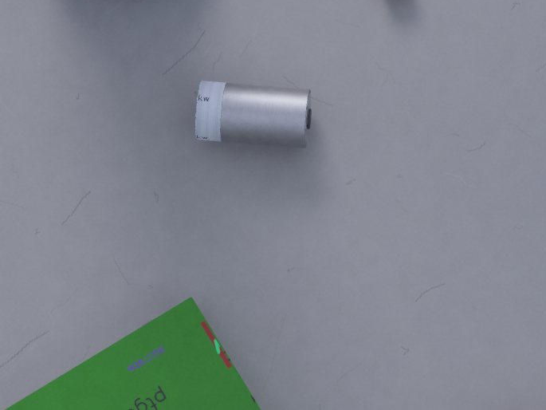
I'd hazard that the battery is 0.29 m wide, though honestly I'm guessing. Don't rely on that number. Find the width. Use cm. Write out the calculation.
Distance ≈ 169.1 cm
Opposite edges: (251, 143), (255, 85)
Size in the image = √((255 - 251)² + (143 - 85)²) = 58 px
Focal length ≈ 3060 px
Physical size = distance × size in the image / focal length = 169.1 × 58 / 3060 = 3.2 cm
